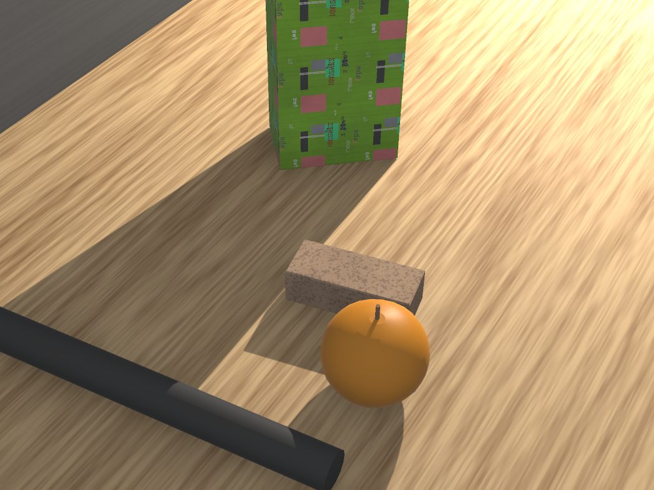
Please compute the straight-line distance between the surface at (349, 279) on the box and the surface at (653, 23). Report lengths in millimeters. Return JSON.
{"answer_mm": 456}
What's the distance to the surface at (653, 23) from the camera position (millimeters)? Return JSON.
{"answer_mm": 924}
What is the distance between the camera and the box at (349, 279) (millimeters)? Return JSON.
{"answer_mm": 640}
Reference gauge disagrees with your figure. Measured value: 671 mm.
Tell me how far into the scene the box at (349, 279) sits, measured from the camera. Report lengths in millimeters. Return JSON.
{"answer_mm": 671}
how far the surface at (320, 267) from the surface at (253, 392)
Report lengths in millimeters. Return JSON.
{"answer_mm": 98}
